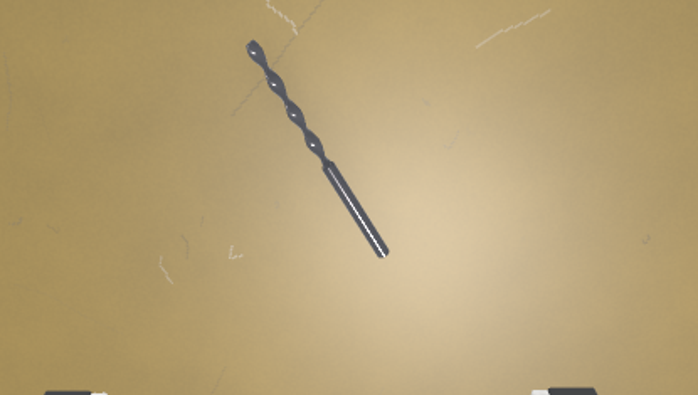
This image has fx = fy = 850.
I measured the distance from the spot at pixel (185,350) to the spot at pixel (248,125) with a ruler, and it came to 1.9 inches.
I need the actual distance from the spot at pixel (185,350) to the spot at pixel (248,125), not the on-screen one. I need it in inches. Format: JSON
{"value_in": 1.9}
